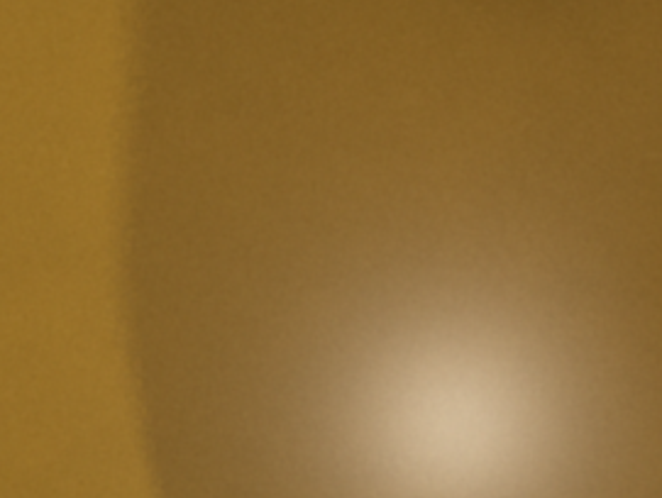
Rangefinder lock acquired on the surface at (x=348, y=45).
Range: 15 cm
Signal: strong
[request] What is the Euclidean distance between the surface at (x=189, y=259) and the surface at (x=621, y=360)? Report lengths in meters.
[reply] 0.067 meters
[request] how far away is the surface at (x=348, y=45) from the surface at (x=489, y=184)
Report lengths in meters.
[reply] 0.033 meters
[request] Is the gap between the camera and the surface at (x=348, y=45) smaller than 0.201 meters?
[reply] yes
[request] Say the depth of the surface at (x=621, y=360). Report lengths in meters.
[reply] 0.129 meters
